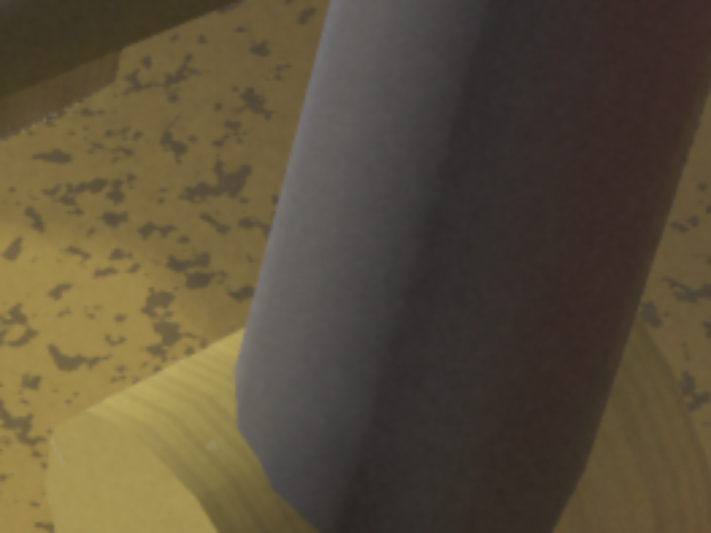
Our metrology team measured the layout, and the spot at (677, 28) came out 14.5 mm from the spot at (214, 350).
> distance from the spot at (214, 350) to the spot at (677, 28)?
About 14.5 centimetres, going by the photo. Is 14.5 mm a typo?
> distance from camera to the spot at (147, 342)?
146.3 centimetres
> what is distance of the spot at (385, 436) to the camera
121.3 centimetres
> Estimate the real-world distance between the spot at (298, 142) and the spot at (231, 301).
27.1 centimetres
